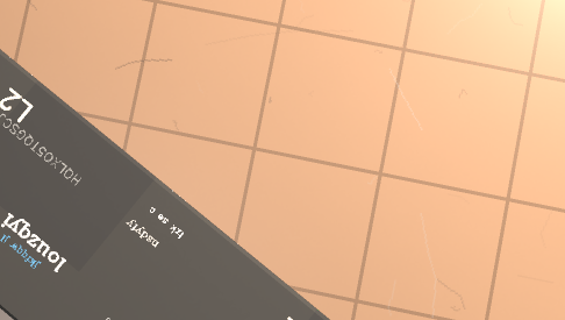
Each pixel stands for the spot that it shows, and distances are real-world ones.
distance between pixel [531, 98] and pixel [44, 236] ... 0.129 m
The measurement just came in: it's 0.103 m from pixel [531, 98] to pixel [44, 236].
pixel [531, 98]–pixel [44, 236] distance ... 0.103 m
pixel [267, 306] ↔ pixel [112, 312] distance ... 0.027 m
